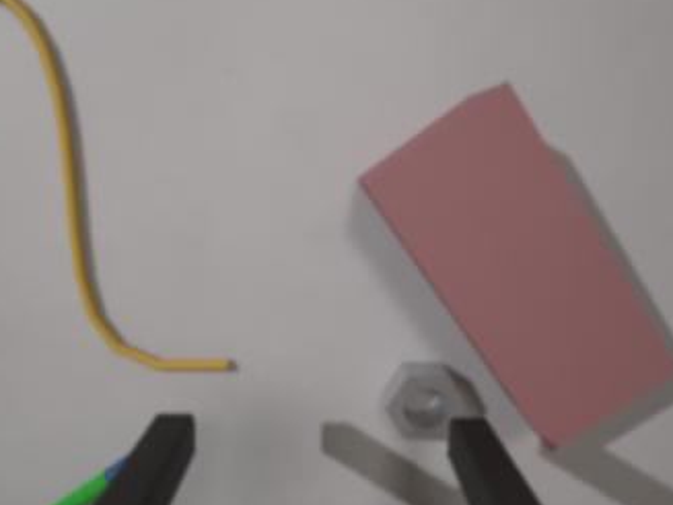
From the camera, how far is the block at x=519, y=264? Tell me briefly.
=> Estimated at 15 centimetres.
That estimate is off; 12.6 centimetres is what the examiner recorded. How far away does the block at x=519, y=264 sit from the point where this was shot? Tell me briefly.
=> It's 12.6 centimetres.
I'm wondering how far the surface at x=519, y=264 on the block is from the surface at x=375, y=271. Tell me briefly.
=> It comes to 4.6 centimetres.
